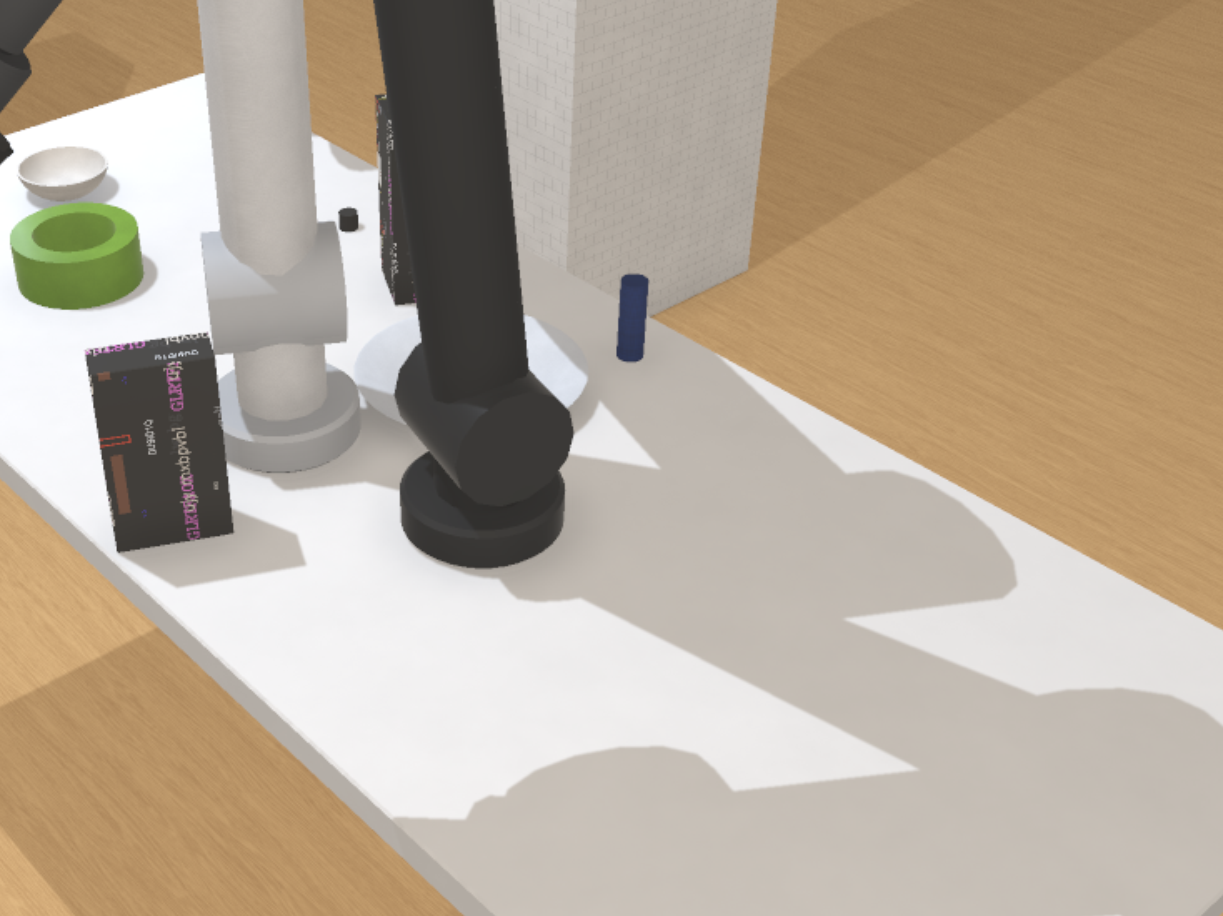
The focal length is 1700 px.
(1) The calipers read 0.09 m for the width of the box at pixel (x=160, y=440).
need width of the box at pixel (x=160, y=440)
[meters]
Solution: 0.09
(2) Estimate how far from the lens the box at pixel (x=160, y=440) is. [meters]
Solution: 1.27
